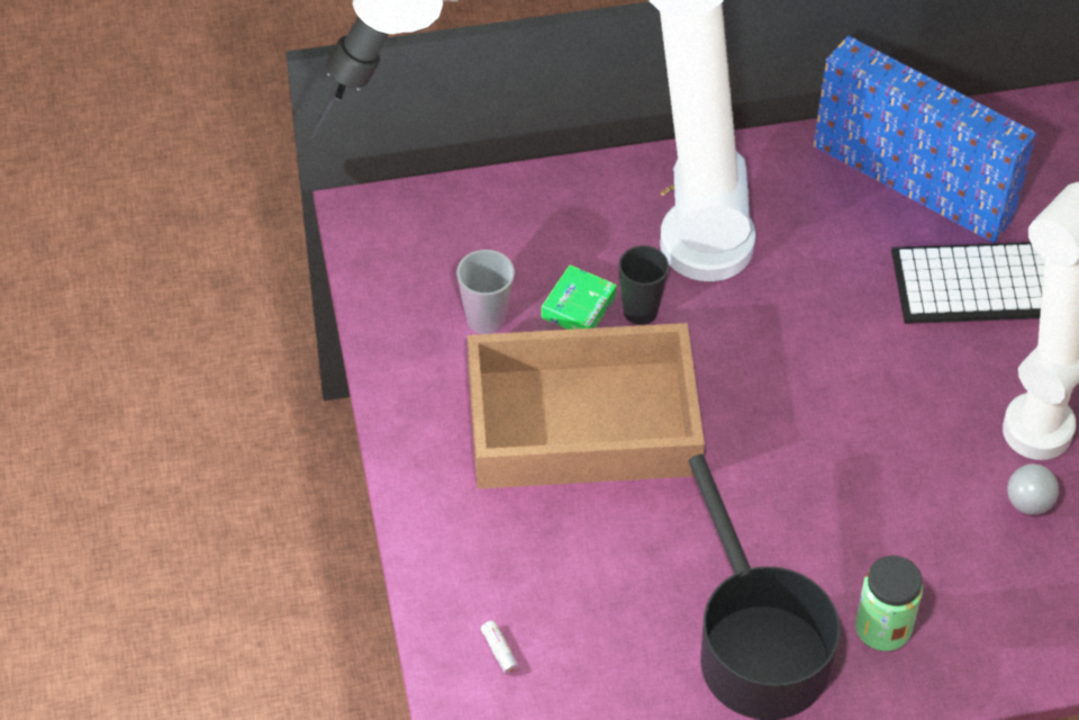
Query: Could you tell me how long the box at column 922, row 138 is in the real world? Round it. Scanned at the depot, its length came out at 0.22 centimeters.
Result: I think there's been a mix-up: it looks like 32 centimeters, not 0.22 centimeters.
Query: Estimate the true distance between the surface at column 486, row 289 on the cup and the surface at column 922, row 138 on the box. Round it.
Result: about 65 centimeters
